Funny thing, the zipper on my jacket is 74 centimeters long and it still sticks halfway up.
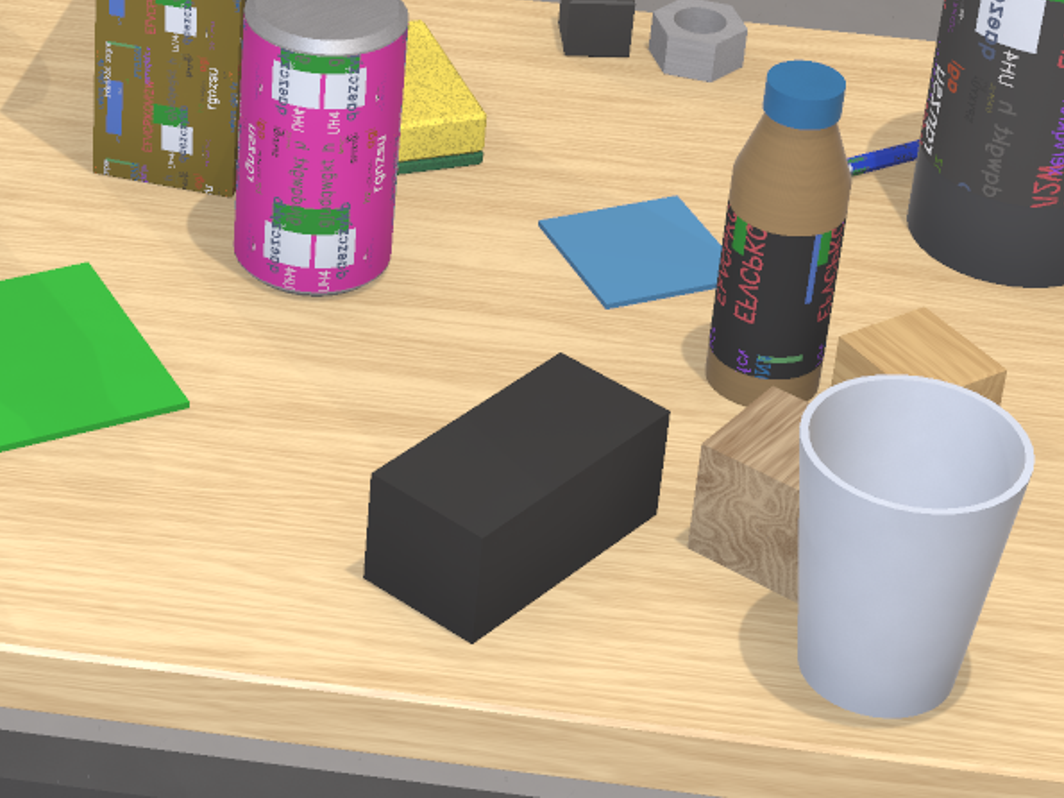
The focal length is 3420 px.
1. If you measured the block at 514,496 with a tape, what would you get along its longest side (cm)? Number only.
12
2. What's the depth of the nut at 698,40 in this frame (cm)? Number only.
156
